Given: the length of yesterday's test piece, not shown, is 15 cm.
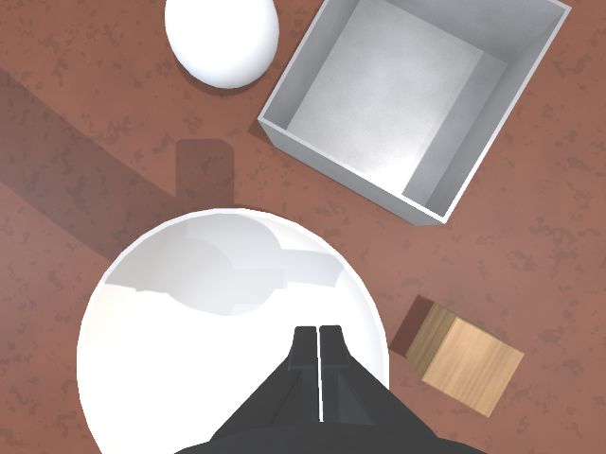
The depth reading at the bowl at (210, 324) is 23.6 cm.
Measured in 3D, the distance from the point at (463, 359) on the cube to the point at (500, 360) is 1.9 cm.
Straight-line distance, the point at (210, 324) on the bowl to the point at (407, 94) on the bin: 20.6 cm.
